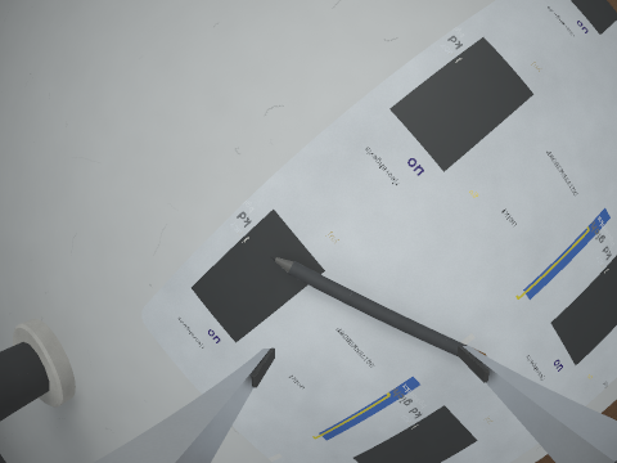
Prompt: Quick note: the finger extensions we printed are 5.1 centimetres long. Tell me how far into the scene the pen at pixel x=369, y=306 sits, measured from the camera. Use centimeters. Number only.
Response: 16.5

